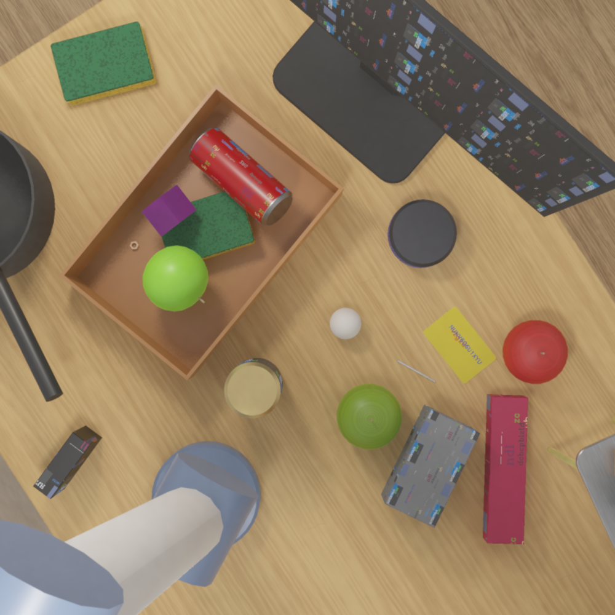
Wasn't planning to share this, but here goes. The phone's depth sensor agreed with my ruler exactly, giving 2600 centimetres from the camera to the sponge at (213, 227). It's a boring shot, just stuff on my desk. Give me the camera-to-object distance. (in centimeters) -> It looks closer to 131 centimetres, so I'd double-check that 2600 centimetres.
